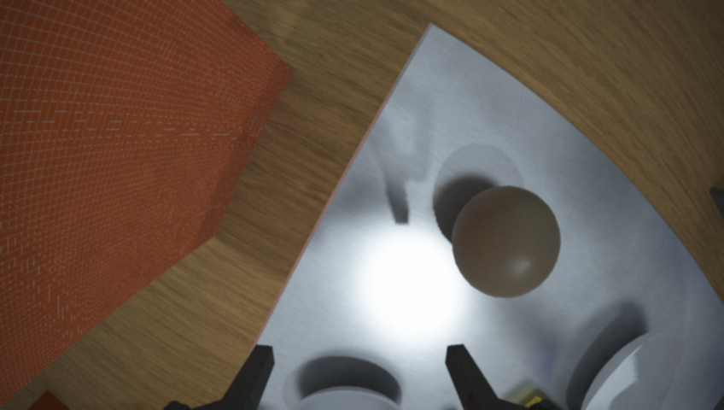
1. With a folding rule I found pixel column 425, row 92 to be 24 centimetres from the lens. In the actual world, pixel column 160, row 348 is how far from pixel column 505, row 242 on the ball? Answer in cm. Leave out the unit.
214.3
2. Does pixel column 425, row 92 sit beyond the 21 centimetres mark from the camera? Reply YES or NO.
YES
